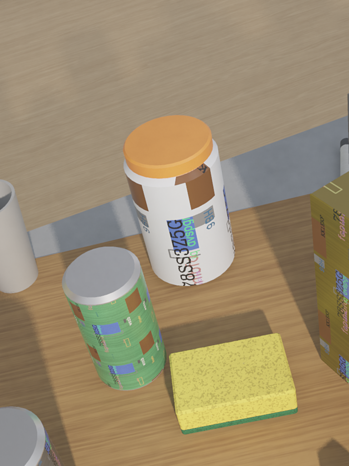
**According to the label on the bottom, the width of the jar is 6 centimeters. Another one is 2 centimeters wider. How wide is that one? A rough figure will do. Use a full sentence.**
Going by the figure you gave, it's 8 centimeters.

